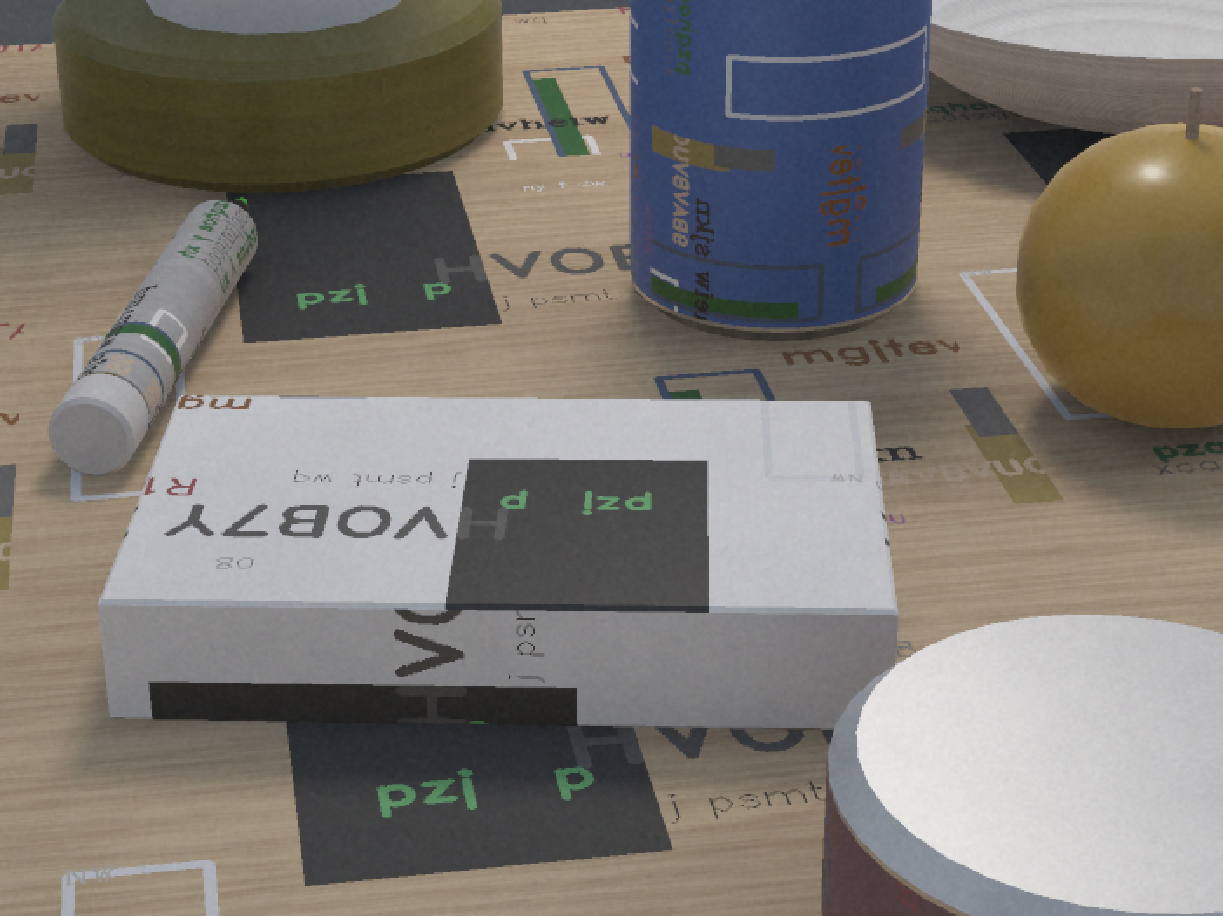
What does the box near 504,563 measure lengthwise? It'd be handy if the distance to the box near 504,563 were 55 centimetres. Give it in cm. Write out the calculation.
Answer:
Distance from the camera ≈ 45.4 cm
Edges: (116, 557), (891, 565)
Size in pixels = √((891 - 116)² + (565 - 557)²) = 775 px
Focal length ≈ 2650 px
Physical size = distance from the camera · size in pixels / focal length = 45.4 · 775 / 2650 = 13.3 cm
